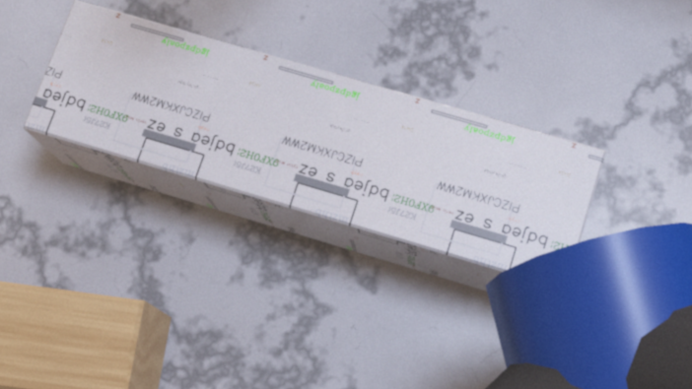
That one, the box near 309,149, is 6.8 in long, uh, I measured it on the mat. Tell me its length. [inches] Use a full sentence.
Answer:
Along its longest axis, the box near 309,149 measures 6.8 in.
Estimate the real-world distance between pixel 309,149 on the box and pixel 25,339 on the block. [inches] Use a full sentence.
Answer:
The Euclidean distance from pixel 309,149 on the box to pixel 25,339 on the block measures 4 in.
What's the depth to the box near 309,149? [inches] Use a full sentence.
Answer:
The box near 309,149 has a depth from the camera of 11.6 in.
